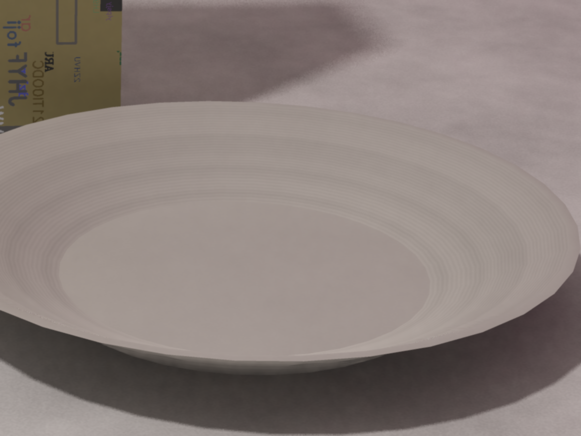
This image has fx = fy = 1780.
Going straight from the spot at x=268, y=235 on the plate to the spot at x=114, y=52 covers 9.7 centimetres.
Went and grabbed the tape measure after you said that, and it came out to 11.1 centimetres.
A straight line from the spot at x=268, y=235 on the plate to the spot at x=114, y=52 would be 11.1 centimetres long.
